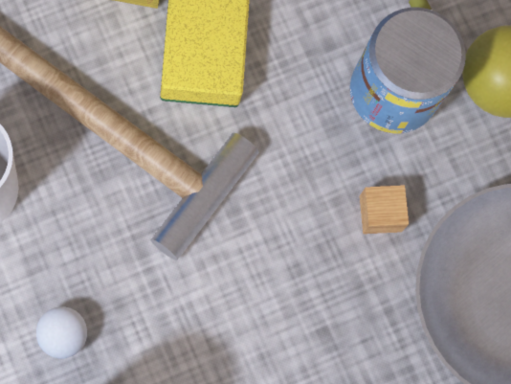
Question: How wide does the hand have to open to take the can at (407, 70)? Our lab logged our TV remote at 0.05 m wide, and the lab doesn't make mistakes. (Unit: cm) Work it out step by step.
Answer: Depth ≈ 129.4 cm
Endpoints: (364, 48), (448, 93)
Apparent span = √((448 − 364)² + (93 − 48)²) = 95 px
Focal length ≈ 1700 px
Real span = depth × apparent span ÷ focal length = 129.4 × 95 ÷ 1700 = 7.2 cm
